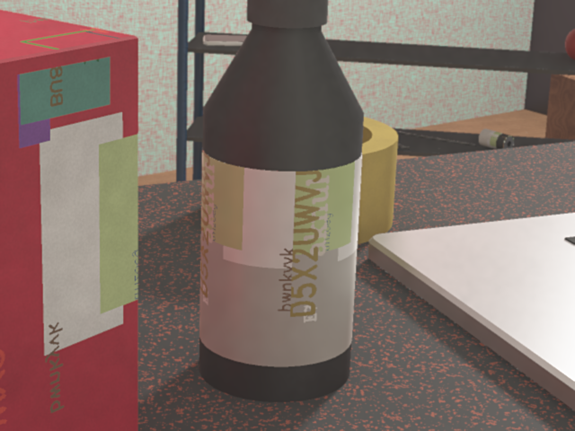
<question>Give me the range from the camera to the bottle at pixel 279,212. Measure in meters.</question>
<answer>0.489m</answer>
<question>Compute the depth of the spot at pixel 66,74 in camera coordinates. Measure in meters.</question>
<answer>0.395m</answer>
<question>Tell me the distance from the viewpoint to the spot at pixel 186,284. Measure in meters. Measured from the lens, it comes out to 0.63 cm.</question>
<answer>It looks closer to 0.628m, so I'd double-check that 0.63 cm.</answer>
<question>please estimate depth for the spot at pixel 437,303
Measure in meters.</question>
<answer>0.604m</answer>
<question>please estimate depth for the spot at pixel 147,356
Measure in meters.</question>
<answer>0.549m</answer>
